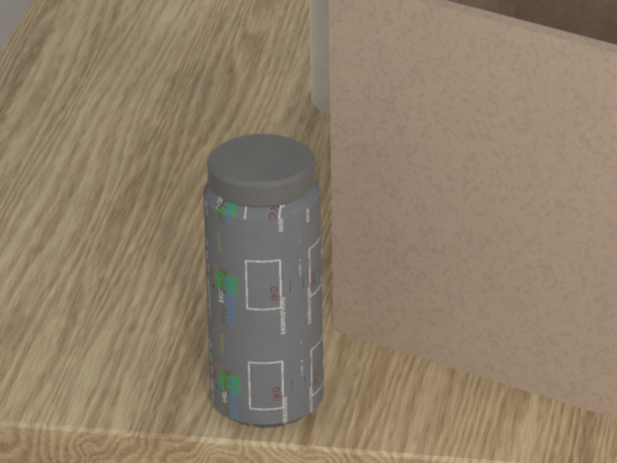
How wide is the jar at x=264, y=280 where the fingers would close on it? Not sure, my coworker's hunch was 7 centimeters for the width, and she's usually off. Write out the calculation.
Distance ≈ 175.7 cm
Edges: (206, 281), (321, 279)
Span in pixels = √((321 - 206)² + (281 - 279)²) = 115 px
Focal length ≈ 3340 px
Real span = distance × span in pixels / focal length = 175.7 × 115 / 3340 = 6.0 cm
